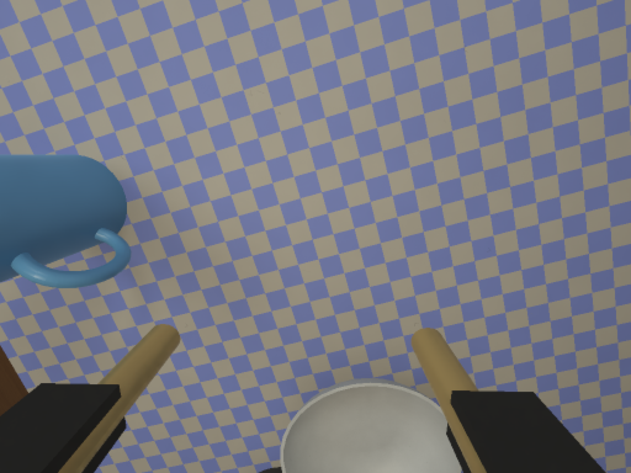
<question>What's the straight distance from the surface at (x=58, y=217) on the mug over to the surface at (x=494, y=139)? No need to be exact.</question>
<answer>12 inches</answer>
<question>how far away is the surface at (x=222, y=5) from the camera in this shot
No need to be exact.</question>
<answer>9 inches</answer>
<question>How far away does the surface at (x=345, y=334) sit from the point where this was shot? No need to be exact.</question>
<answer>11 inches</answer>
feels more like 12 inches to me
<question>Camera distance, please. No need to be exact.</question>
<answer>11 inches</answer>
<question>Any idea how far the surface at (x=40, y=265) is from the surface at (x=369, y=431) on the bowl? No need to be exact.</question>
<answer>12 inches</answer>
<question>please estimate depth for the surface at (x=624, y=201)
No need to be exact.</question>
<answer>10 inches</answer>
